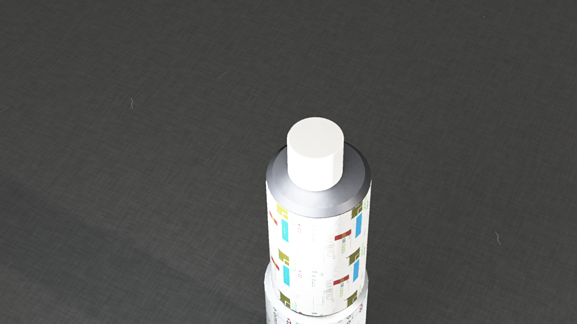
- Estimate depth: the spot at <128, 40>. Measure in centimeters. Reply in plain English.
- 119.9cm.
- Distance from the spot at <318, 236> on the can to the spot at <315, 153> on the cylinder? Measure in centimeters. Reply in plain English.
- Estimated: 5.9cm.
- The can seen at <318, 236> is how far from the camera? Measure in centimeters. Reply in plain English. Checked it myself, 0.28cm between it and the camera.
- 0.28cm can't be right. It looks like about 68.6cm.
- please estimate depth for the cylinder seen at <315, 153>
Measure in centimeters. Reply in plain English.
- Close to 65.8cm.
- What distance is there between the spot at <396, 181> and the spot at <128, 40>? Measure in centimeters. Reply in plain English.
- 34.2cm or so.
